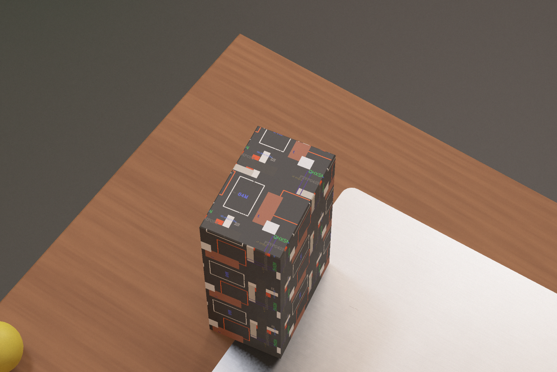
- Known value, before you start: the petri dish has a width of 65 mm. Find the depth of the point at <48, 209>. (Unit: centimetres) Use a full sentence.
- In camera coordinates, the point at <48, 209> has a depth of 189.6 centimeters.
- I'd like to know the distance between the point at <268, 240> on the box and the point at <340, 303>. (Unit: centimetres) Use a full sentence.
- A string stretched from the point at <268, 240> on the box to the point at <340, 303> would measure 17.5 centimeters.
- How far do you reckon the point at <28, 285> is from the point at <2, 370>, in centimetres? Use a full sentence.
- The point at <28, 285> and the point at <2, 370> are 9.1 centimeters apart.
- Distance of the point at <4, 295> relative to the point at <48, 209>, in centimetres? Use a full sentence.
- In the real scene, the point at <48, 209> and the point at <4, 295> are separated by 14.6 centimeters, point to point.
